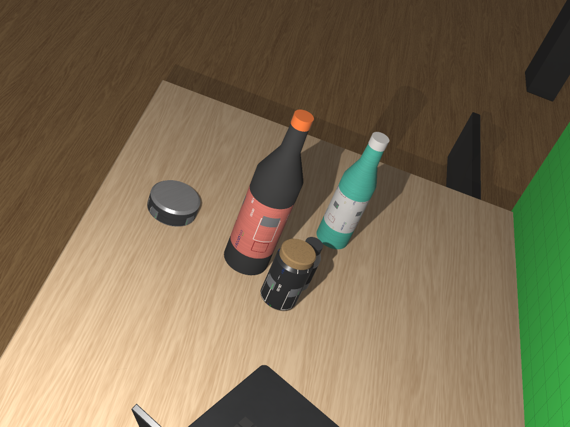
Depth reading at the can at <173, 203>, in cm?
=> 144
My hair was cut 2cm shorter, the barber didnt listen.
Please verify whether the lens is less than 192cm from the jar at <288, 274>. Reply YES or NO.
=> YES.
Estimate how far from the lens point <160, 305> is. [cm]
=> 131
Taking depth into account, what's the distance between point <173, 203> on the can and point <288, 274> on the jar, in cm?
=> 25
